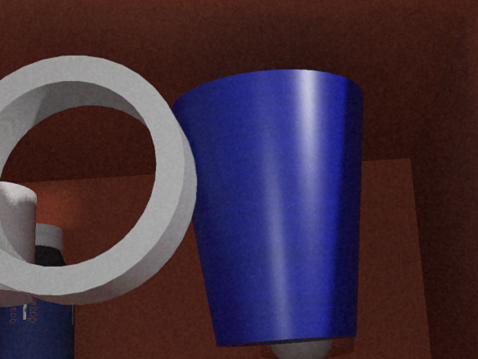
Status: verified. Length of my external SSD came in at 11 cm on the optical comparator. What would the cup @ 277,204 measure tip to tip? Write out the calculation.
Distance from the camera ≈ 29.8 cm
Edge pixels: (264, 70), (287, 342)
Apparent size = √((287 − 264)² + (342 − 70)²) = 273 px
Focal length ≈ 760 px
True size = distance from the camera × apparent size / focal length = 29.8 × 273 / 760 = 10.7 cm
